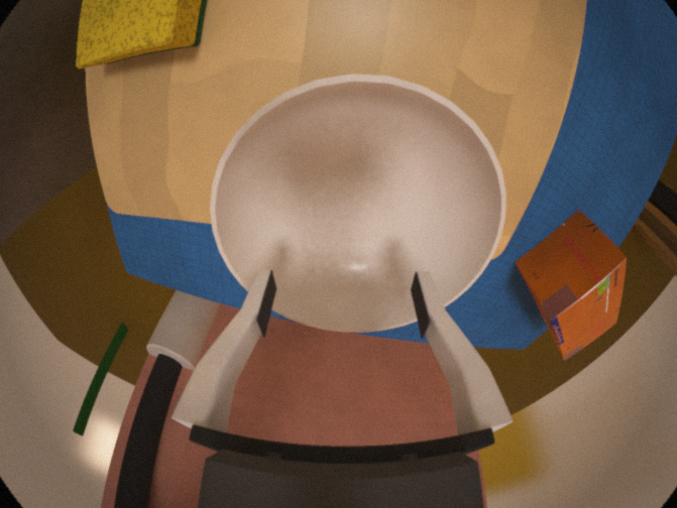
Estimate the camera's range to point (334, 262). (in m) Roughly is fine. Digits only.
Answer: 0.19
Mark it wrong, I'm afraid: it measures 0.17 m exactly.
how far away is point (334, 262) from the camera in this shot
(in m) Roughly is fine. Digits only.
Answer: 0.17
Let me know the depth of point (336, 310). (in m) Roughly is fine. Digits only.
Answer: 0.17
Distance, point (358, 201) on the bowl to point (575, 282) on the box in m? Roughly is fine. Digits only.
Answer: 0.17
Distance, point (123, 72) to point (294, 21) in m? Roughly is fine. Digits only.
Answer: 0.11
